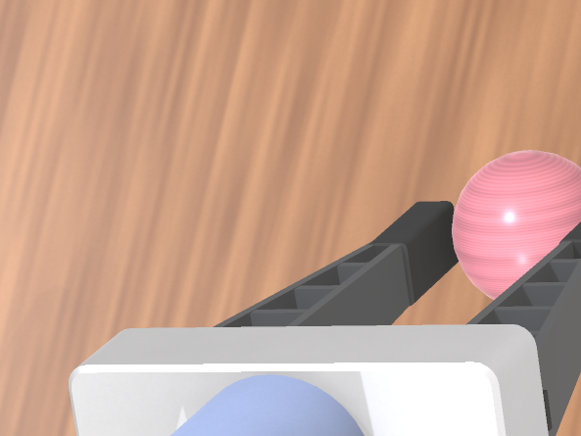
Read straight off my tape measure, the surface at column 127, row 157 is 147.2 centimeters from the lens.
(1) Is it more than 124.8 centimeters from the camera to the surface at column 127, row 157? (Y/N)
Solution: Y
